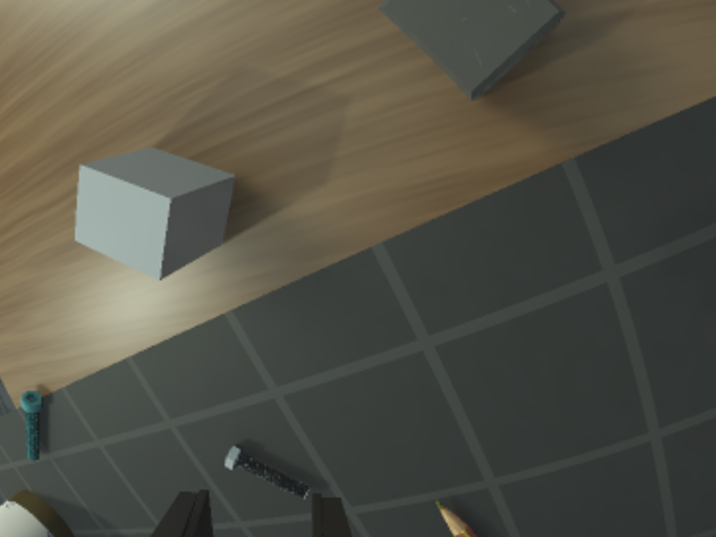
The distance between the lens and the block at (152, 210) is 12.6 cm.
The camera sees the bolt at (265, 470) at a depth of 18.6 cm.
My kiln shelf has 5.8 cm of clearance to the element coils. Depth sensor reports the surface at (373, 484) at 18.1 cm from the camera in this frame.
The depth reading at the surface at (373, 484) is 18.1 cm.
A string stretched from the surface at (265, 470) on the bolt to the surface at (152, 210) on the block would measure 11.4 cm.
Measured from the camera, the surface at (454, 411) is 16.1 cm away.
